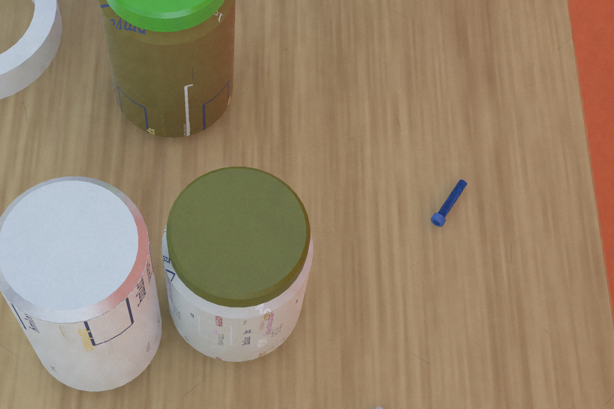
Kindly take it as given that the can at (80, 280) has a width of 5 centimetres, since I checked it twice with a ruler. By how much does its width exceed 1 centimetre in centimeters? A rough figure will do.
4 centimetres
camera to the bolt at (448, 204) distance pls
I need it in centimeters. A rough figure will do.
about 45 centimetres
